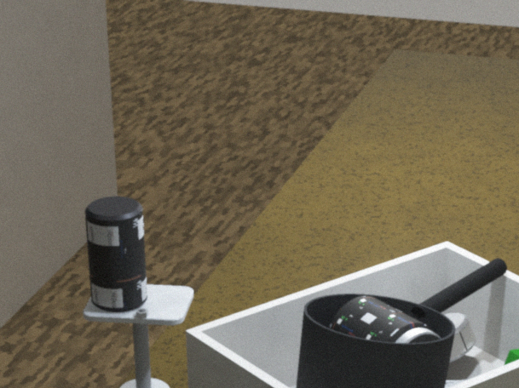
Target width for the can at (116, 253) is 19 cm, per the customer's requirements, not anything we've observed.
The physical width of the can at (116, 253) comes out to 6 cm.
